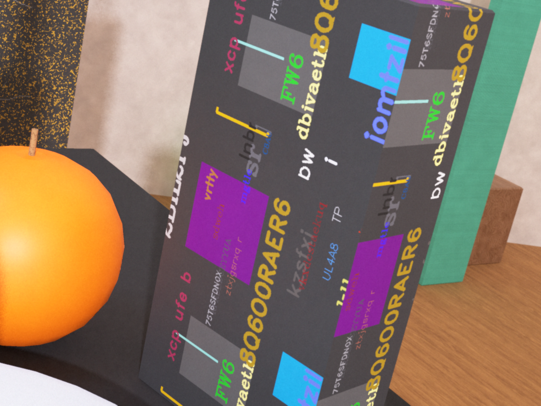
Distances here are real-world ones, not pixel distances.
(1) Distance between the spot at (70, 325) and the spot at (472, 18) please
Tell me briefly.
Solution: Close to 7.3 in.
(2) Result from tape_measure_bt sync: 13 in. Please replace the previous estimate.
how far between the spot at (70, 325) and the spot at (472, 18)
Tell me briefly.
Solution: Based on your figure, 13 in.
